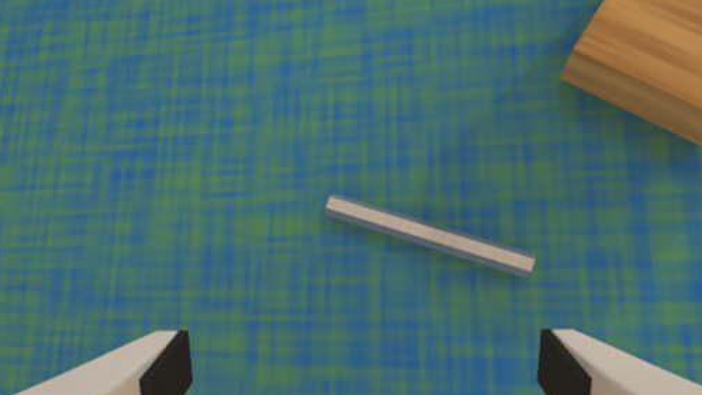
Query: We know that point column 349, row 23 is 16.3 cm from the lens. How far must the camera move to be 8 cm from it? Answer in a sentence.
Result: Going by the figure you gave, it's 8.3 cm.
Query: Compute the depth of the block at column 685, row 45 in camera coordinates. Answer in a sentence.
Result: That's 12.2 cm.
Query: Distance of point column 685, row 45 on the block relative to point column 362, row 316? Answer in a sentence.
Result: It comes to 10.9 cm.
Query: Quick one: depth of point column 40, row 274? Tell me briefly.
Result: Depth: 16.4 cm.
